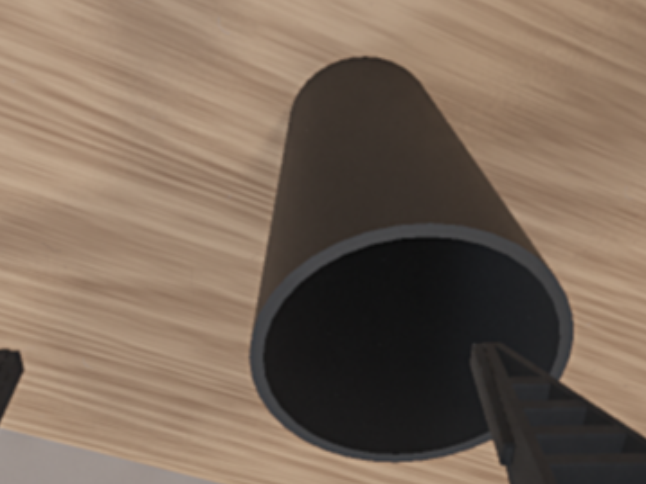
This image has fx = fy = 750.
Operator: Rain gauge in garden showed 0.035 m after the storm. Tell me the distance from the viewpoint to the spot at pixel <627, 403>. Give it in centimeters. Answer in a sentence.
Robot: The spot at pixel <627, 403> has a depth from the camera of 34.7 centimetres.
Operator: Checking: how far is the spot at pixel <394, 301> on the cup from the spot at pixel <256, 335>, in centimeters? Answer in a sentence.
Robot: In the real scene, the spot at pixel <394, 301> on the cup and the spot at pixel <256, 335> are separated by 7.2 centimetres, point to point.
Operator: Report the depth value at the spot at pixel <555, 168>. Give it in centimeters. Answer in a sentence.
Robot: The spot at pixel <555, 168> is at a depth of 27.2 centimetres.
